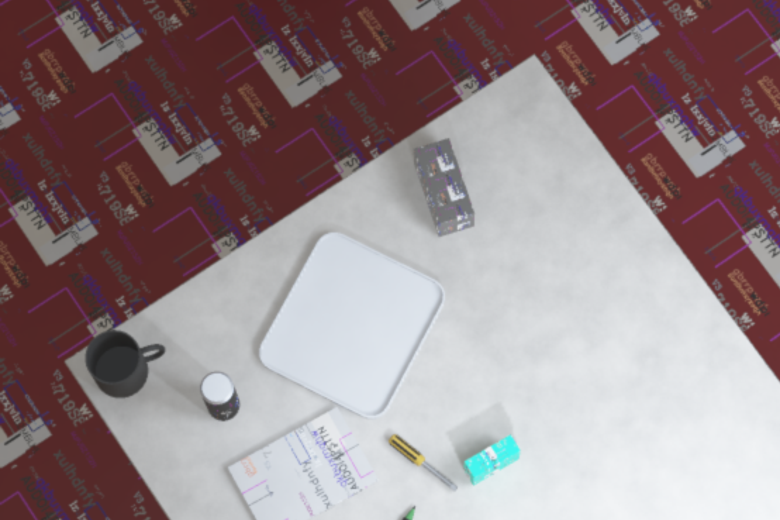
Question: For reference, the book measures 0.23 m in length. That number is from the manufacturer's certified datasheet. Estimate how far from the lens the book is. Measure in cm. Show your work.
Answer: Real size = 23.0 cm (given)
Endpoints: (248, 505), (357, 444)
Size in pixels = √((357 - 248)² + (505 - 444)²) = 125 px
Focal length ≈ 2360 px
Depth = focal length × real size / size in pixels = 2360 × 23.0 / 125 = 434.2 cm
